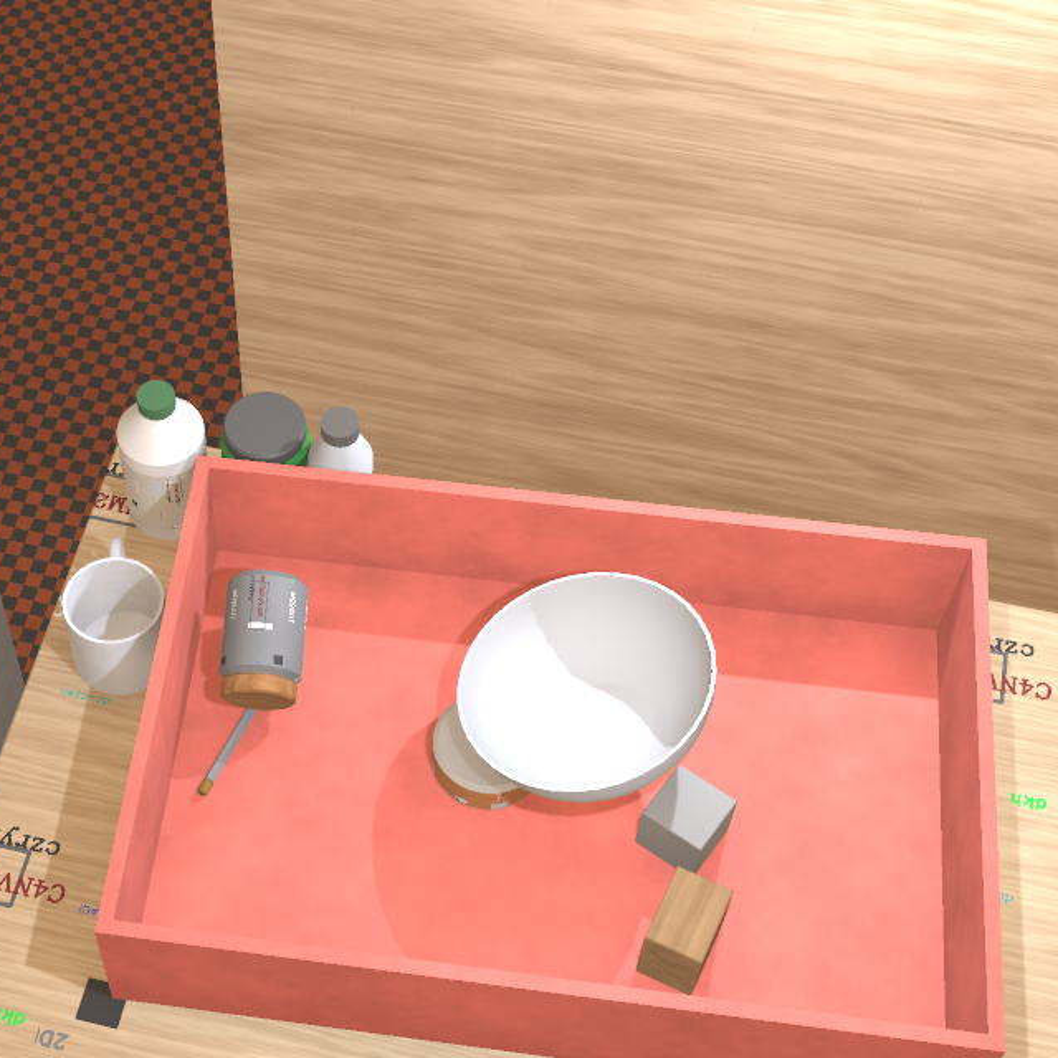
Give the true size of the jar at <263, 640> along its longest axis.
I make the jar at <263, 640> about 0.3 ft.
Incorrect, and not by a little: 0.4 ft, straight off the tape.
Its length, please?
From what you told me, 0.4 ft.
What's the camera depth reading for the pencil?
It's 6.1 ft away.
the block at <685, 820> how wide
0.2 ft wide.
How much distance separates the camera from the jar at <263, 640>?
6 ft.
